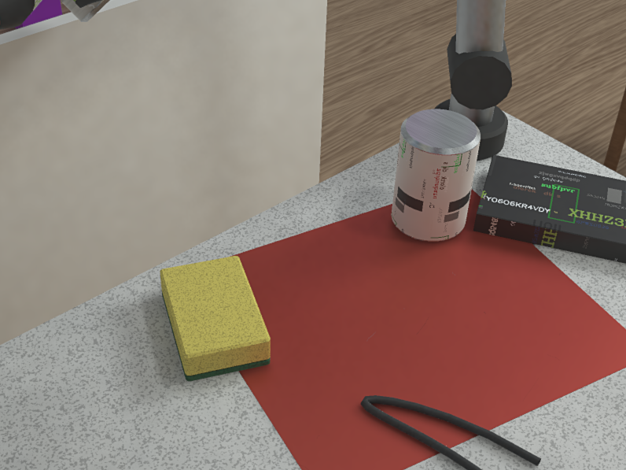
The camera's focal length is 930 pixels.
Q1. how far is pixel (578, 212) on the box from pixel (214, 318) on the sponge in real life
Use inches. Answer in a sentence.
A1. My estimate is 15 inches.

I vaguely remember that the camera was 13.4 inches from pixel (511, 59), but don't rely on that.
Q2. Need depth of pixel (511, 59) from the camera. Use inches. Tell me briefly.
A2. Estimated at 104.8 inches.

